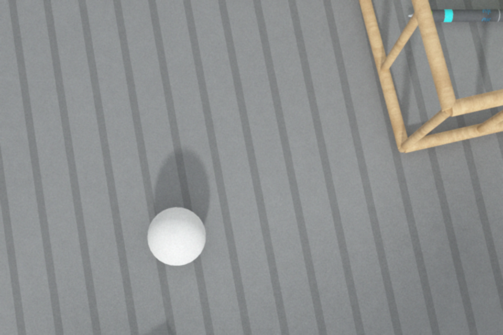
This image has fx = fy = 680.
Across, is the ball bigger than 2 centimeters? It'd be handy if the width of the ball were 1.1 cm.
yes
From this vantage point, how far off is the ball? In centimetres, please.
about 39.6 centimeters
